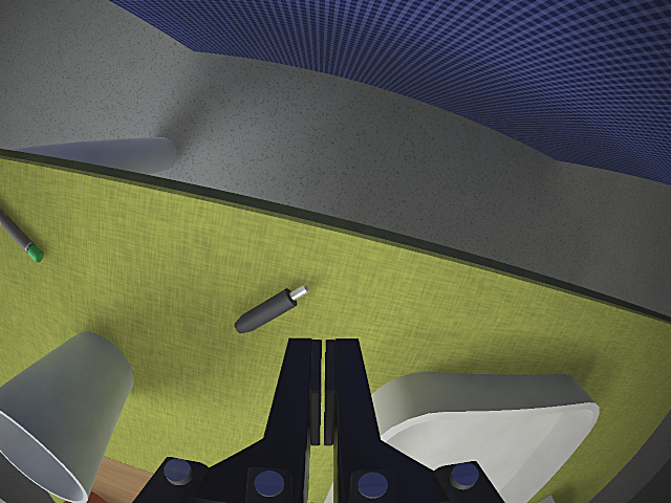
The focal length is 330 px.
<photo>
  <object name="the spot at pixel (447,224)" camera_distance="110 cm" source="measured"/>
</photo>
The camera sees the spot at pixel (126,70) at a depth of 86.3 cm.
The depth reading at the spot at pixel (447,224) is 110 cm.
